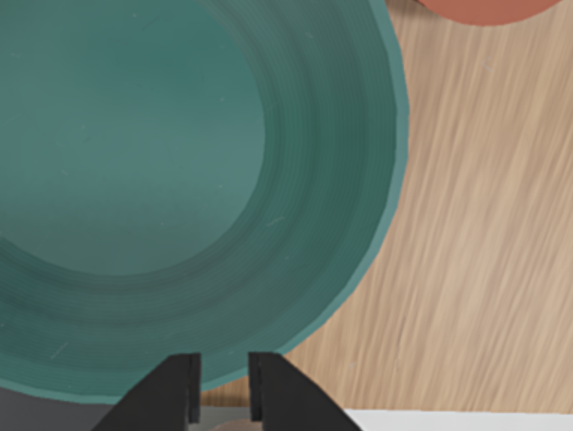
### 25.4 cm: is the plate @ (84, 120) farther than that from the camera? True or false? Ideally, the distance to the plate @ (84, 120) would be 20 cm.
False

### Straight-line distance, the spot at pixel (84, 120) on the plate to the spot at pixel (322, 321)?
About 8.4 cm

